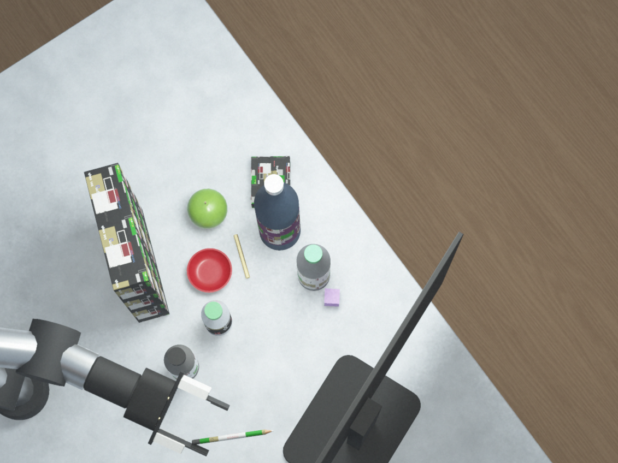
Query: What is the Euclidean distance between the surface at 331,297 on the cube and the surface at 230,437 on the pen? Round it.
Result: 0.4 meters.
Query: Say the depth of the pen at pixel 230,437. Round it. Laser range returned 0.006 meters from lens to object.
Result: I think there's been a mix-up: it looks like 1.9 meters, not 0.006 meters.
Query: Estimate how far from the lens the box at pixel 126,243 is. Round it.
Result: 2 meters.
